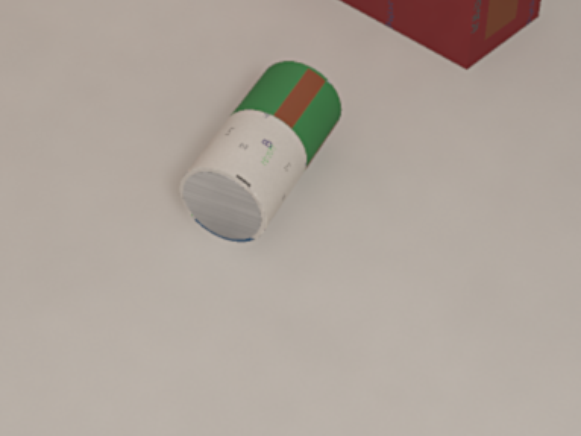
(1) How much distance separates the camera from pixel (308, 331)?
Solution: 32.9 centimeters.
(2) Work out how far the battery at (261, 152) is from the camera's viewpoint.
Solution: 34 centimeters.
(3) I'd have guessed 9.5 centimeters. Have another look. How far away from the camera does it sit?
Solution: 34 centimeters.
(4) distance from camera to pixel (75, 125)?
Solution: 38.6 centimeters.
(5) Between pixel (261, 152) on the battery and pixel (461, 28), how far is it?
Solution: 9 centimeters.
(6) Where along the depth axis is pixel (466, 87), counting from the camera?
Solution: 39.7 centimeters.
